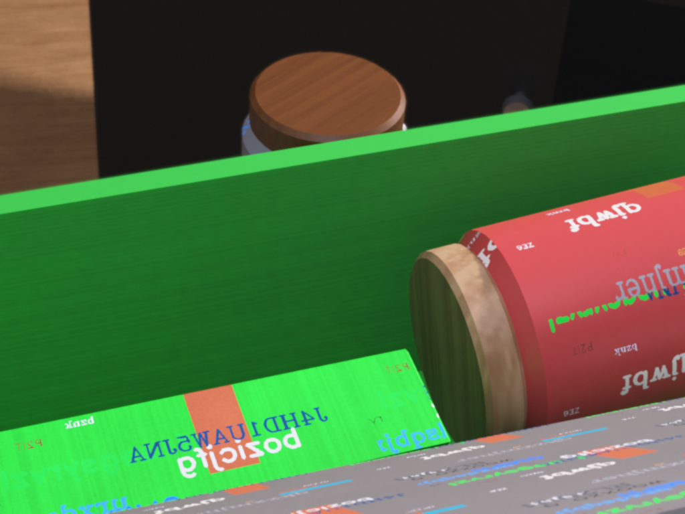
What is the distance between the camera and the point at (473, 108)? 139.7 cm
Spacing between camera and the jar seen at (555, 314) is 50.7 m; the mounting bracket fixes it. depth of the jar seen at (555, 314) That 50.7 m doesn't fit this picture. I'd estimate 50.7 cm.
